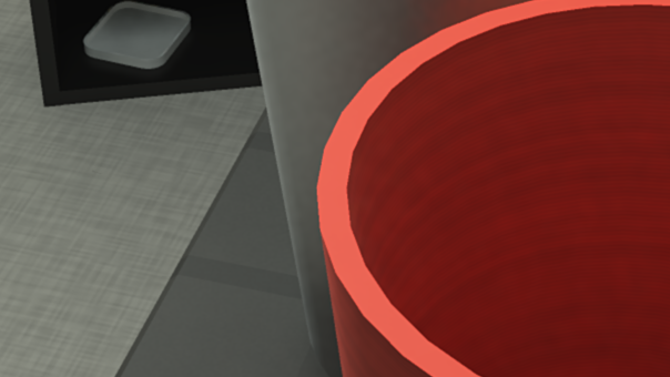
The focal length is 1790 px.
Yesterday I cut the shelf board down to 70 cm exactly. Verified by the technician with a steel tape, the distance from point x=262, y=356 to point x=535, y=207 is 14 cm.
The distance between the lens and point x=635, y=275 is 28.5 cm.
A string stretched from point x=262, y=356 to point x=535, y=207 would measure 14 cm.
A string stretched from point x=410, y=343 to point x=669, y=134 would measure 8.1 cm.
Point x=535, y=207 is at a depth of 27.5 cm.
